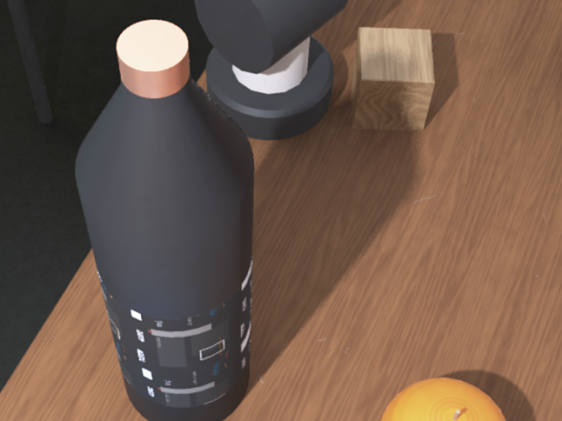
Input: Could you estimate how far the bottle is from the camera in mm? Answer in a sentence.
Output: The camera is 441 millimetres from the bottle.
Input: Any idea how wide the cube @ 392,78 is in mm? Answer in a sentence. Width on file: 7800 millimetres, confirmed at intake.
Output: That 7800 millimetres doesn't fit this picture. I'd estimate 63 millimetres.
